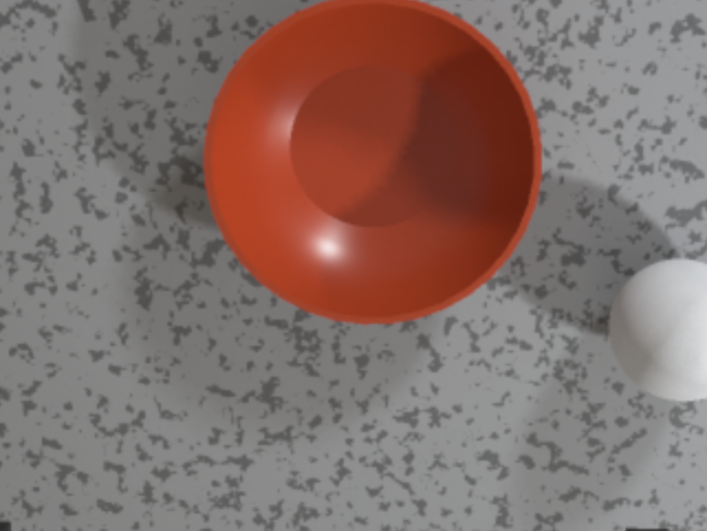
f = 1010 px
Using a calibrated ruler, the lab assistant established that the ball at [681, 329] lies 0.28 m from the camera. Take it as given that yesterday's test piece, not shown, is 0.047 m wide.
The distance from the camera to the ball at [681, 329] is 0.28 m.
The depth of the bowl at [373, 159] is 0.302 m.
